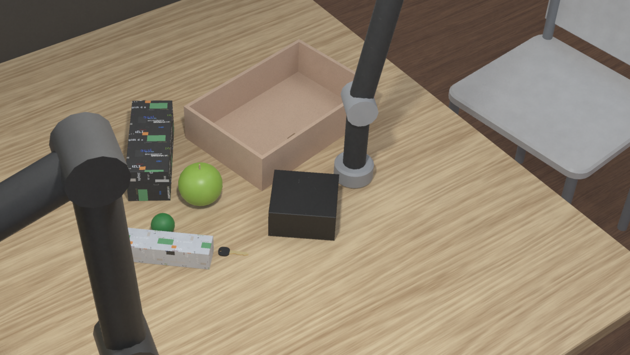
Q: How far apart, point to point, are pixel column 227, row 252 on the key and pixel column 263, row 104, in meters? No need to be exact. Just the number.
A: 0.4
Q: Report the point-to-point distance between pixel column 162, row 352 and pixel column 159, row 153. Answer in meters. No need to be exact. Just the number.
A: 0.4
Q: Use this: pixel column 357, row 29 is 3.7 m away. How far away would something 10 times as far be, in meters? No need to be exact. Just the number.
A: 37
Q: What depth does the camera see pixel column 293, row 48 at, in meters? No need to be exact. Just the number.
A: 2
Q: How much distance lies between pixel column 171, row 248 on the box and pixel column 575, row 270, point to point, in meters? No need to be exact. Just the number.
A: 0.7
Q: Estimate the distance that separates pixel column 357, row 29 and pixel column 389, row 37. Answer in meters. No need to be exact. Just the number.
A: 2.1
